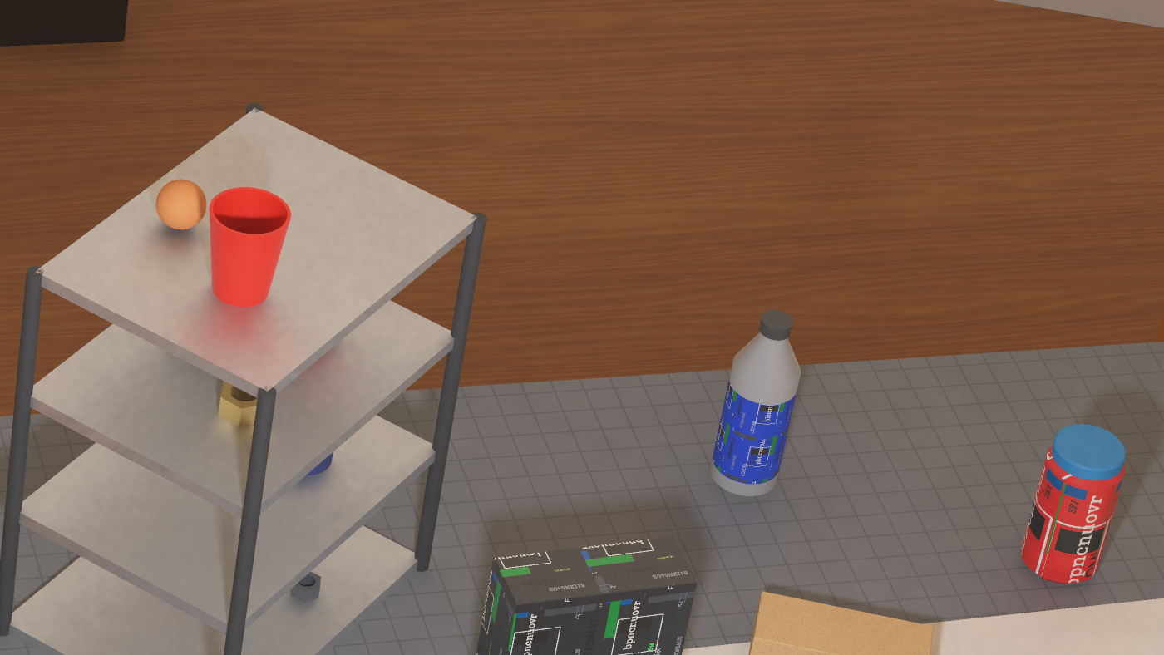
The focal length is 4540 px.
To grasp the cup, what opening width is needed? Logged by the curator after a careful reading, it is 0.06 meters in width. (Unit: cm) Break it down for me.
Real size ≈ 6.0 cm (given)
There's nothing to calculate: the width is 6.0 cm.
